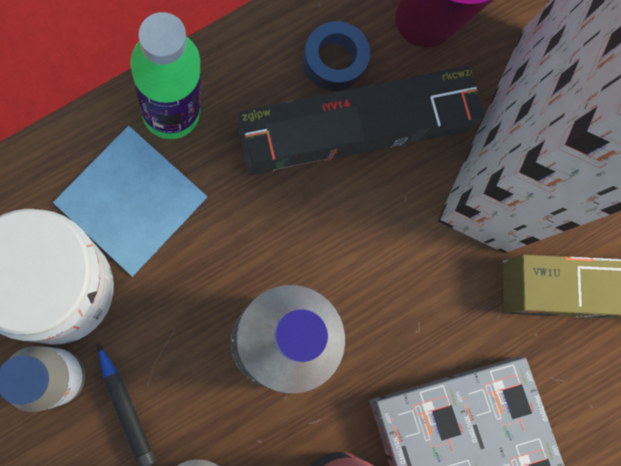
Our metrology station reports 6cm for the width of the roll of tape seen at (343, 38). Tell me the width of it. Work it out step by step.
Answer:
True size = 6.0 cm (as stated)
So the width is 6.0 cm.
